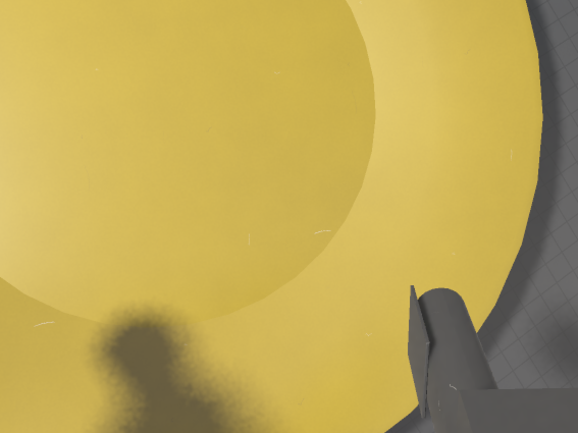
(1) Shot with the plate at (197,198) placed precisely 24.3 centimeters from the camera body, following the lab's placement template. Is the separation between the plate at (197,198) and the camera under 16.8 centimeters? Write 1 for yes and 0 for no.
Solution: 0
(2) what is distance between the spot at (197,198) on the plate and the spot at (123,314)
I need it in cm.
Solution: Straight line: 4.6 centimeters.
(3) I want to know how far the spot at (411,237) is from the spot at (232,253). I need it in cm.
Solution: 6.4 centimeters
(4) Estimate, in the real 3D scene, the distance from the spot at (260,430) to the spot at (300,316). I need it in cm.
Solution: It comes to 4 centimeters.
